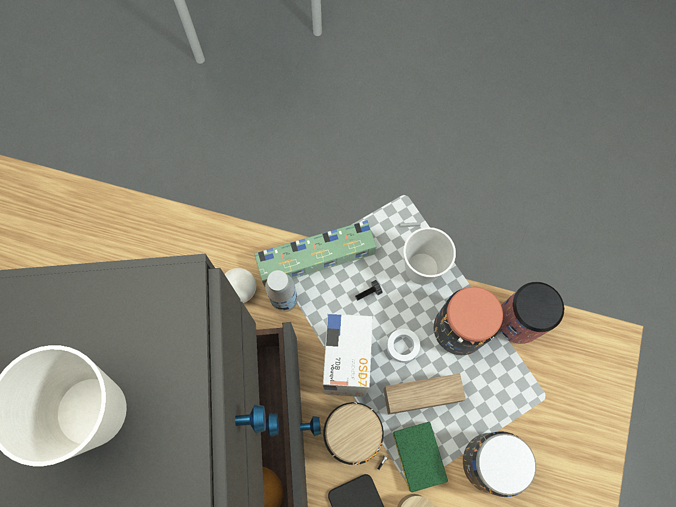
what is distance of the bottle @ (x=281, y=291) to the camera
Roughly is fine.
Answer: 92 cm
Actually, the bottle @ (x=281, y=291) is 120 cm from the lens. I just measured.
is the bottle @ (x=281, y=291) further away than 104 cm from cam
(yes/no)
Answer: yes
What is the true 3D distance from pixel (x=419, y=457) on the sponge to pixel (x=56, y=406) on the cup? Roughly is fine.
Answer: 72 cm
